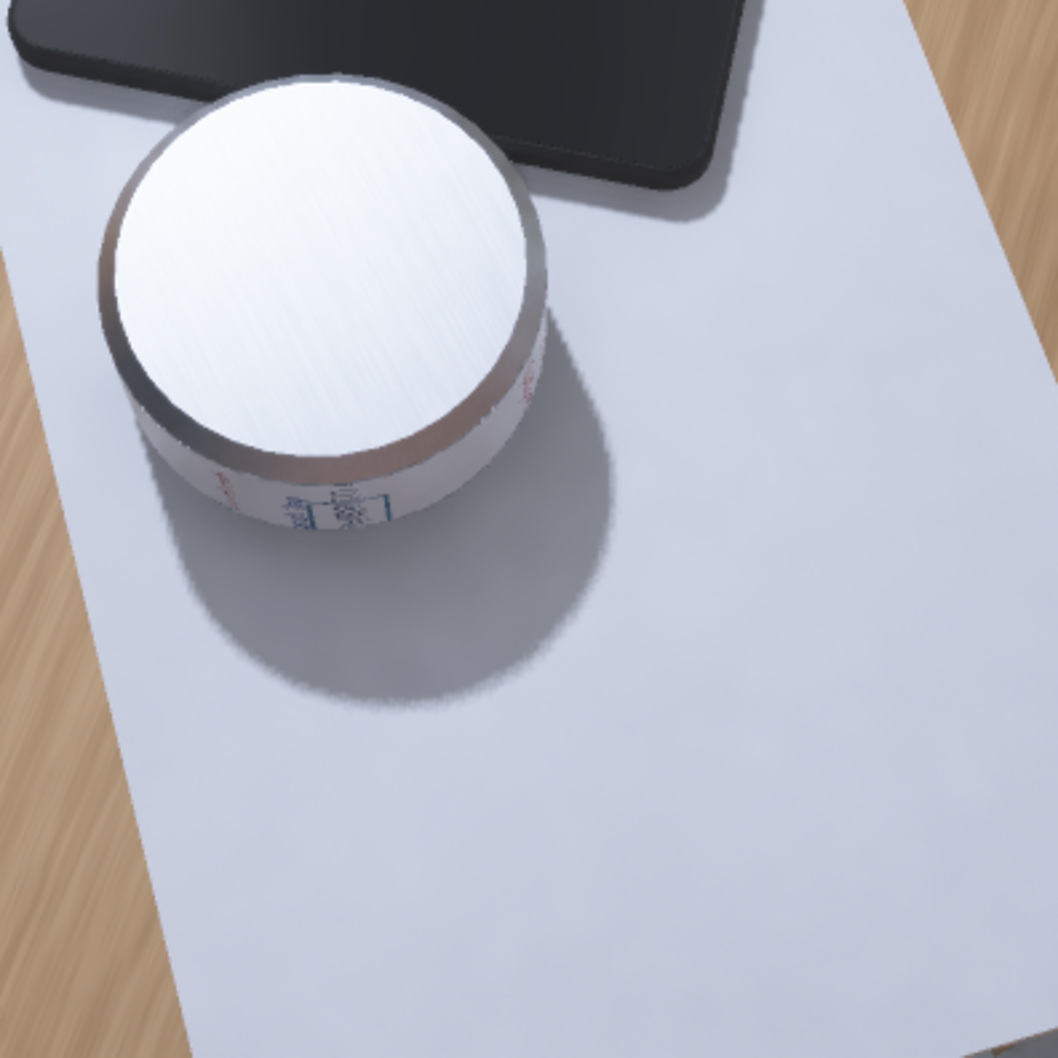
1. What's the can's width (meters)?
0.083 m
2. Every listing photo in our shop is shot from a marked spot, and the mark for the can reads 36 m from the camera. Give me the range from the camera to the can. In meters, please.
36 m can't be right. It looks like about 0.444 m.
